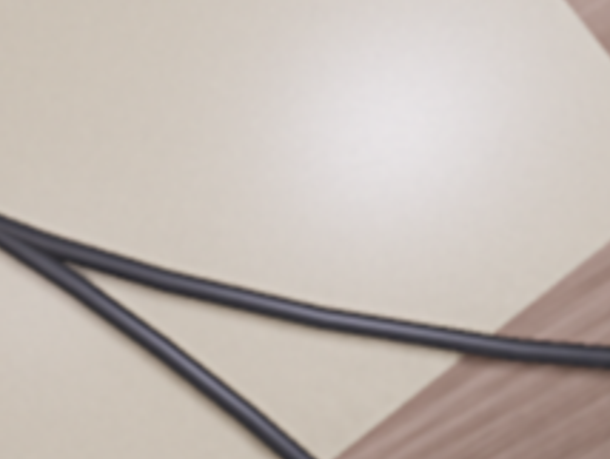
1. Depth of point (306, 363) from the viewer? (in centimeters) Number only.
17.8
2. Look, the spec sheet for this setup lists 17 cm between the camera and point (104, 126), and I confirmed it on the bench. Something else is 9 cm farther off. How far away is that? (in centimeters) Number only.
26
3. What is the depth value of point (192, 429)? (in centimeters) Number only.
16.9
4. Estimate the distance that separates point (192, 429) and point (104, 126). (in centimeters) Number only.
8.6
